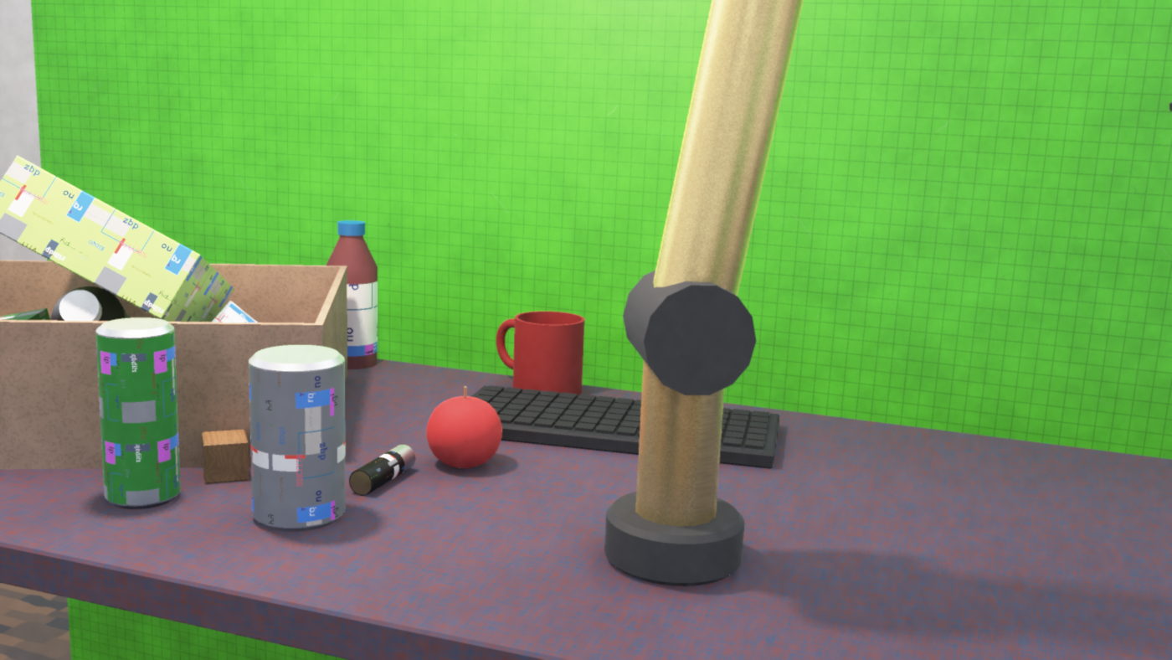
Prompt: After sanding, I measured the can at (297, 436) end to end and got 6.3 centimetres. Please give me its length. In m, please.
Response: It's 0.063 m long.

